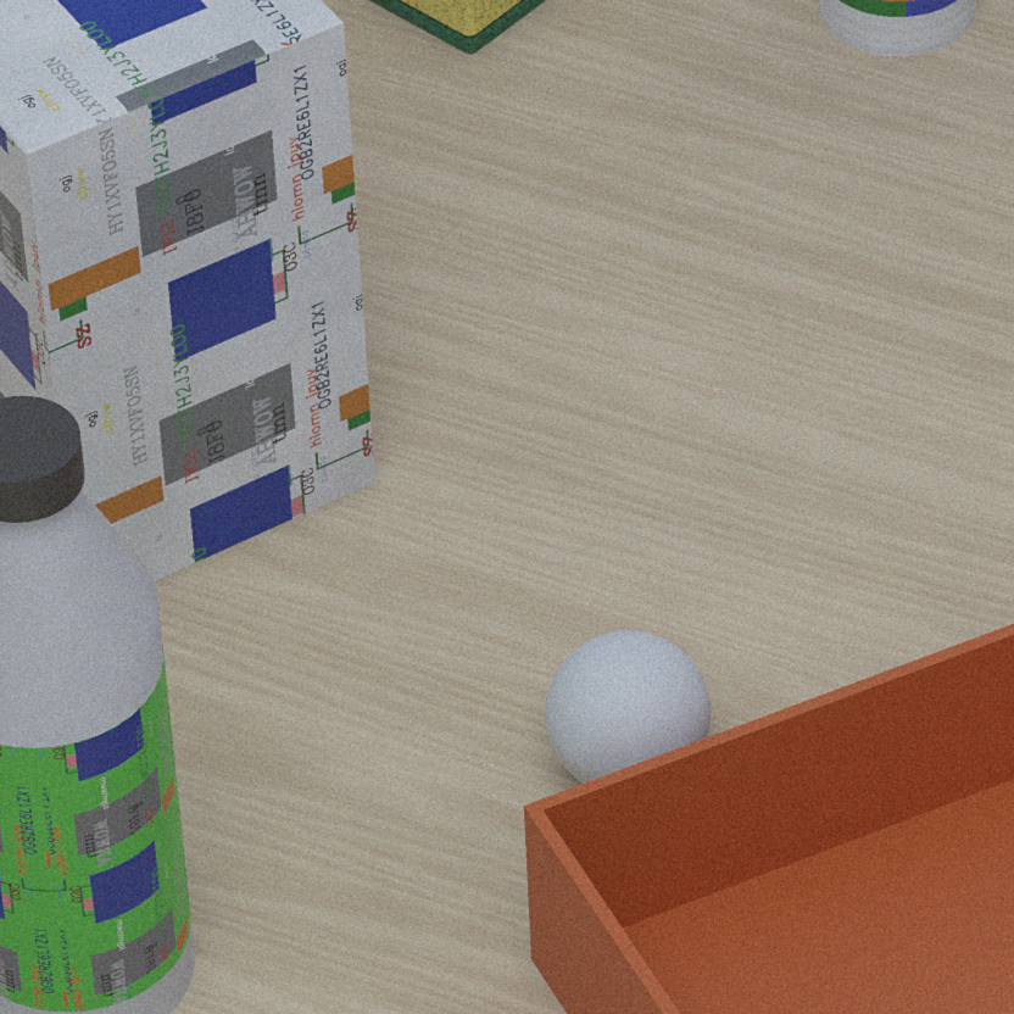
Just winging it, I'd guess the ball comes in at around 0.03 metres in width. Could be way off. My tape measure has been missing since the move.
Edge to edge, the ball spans 0.04 metres.
